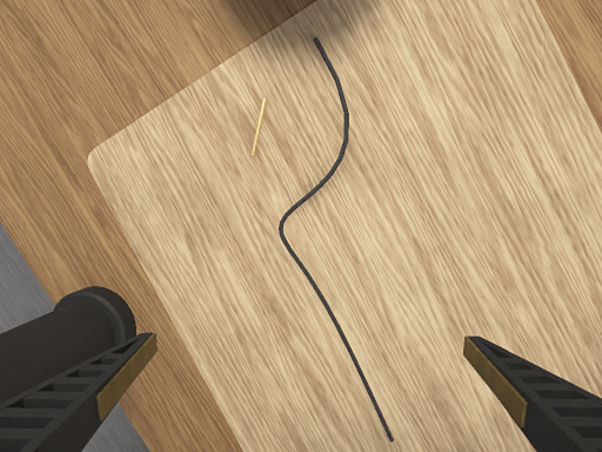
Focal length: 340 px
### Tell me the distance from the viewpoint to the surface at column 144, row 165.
Approx. 34.3 cm

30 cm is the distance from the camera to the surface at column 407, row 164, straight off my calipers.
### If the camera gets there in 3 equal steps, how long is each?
10 cm

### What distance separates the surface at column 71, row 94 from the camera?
Approx. 34.4 cm

